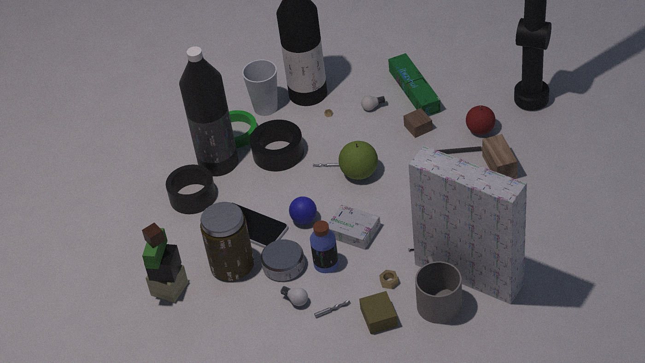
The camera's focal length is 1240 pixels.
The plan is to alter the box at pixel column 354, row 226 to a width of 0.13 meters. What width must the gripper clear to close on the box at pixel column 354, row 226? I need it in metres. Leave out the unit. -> 0.09
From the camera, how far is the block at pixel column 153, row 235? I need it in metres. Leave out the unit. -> 2.32
